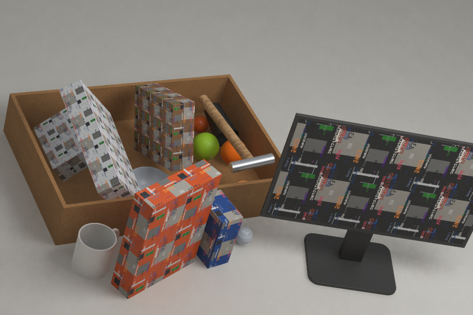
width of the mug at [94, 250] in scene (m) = 0.09
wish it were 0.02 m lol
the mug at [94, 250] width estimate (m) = 0.09
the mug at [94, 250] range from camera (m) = 3
